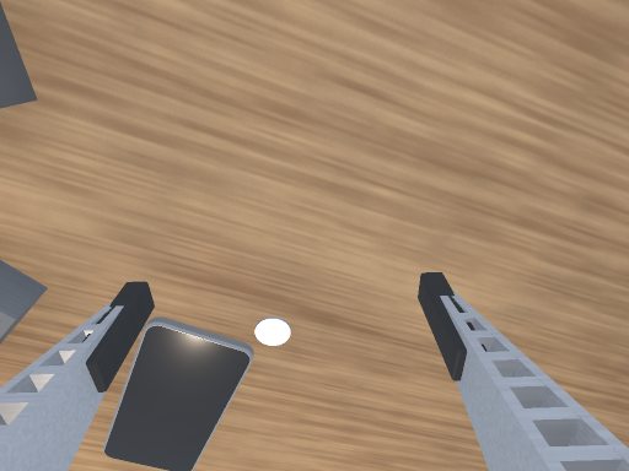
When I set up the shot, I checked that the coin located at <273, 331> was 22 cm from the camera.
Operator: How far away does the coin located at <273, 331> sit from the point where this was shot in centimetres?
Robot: 22
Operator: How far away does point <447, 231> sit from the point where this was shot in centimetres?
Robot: 19.4
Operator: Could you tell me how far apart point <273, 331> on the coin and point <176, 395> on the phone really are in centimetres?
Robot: 7.9
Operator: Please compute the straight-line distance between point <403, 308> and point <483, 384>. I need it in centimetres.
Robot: 15
